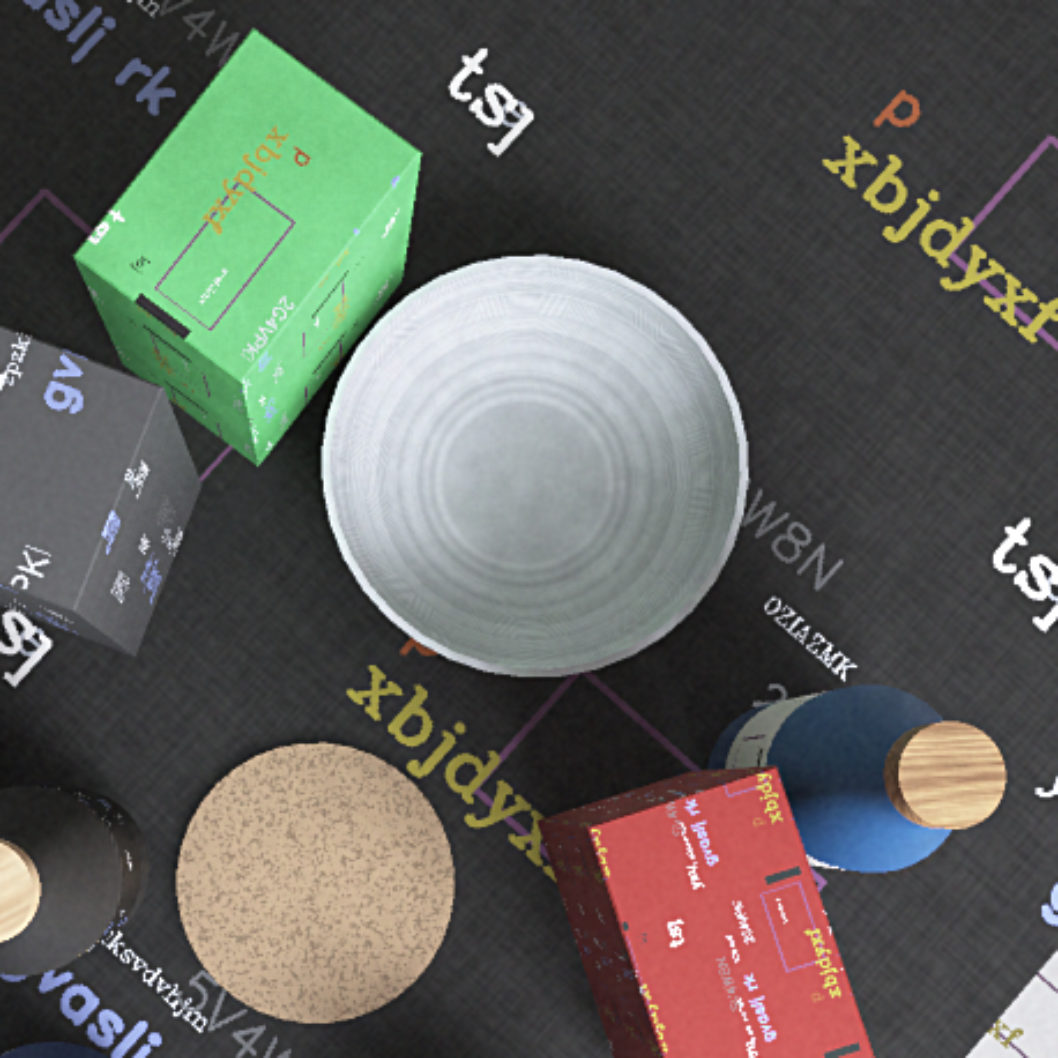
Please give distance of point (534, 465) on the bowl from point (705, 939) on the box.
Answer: Straight line: 23.9cm.
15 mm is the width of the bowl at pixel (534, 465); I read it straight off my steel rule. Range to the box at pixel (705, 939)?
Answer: That's 69.3cm.
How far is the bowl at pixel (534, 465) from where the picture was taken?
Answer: That's 87.4cm.
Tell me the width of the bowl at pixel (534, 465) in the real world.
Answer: About 15.4cm, going by the photo. Is 15 mm a typo?
